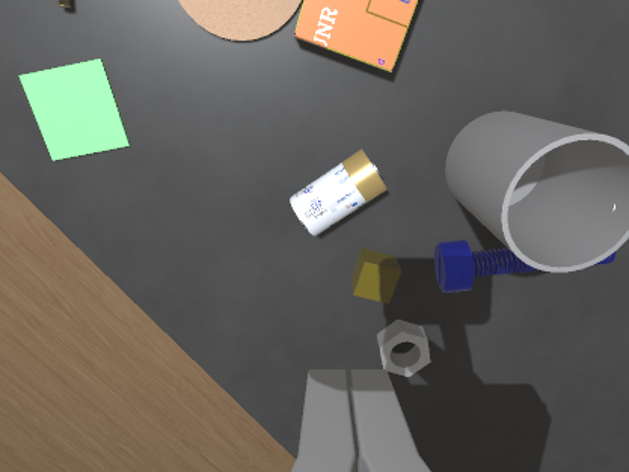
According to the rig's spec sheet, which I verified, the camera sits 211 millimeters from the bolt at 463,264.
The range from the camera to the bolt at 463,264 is 211 millimeters.
